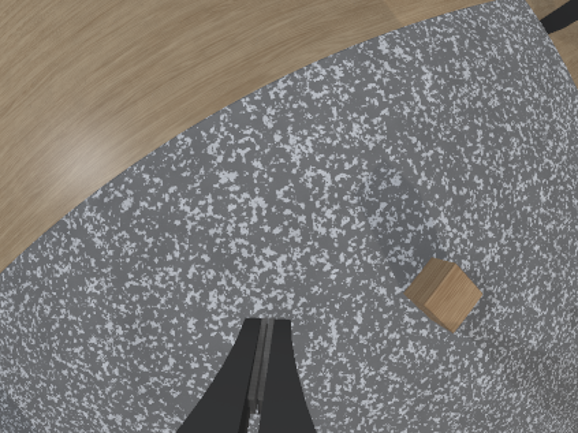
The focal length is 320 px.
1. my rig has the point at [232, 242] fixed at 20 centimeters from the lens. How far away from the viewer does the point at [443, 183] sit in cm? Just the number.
21
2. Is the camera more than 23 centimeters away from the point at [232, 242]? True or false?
false
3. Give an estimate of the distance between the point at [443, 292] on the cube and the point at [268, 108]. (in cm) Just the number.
16
